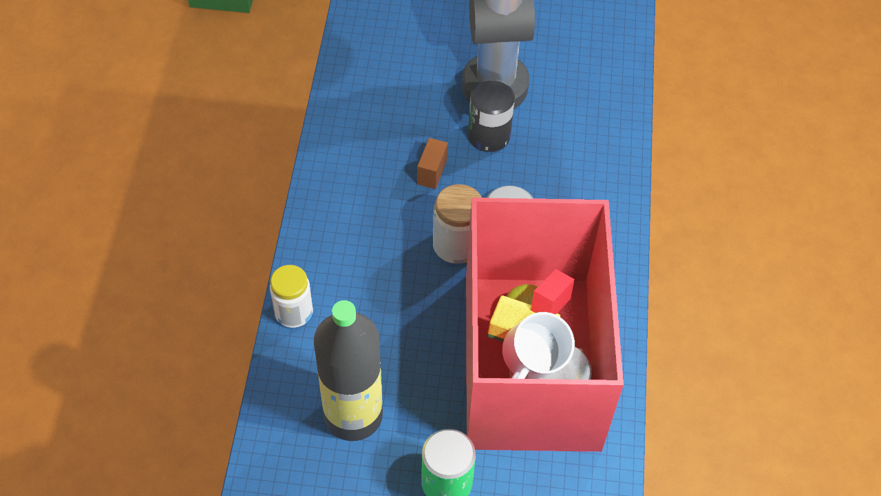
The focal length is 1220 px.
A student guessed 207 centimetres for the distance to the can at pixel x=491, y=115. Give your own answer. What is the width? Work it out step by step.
Depth ≈ 203.8 cm
Edge pixels: (469, 114), (512, 117)
Apparent size = sqrt((512 - 469)^2 + (117 - 114)^2) = 43 px
Actual size = depth * apparent size / focal length = 203.8 * 43 / 1220 = 7.2 cm
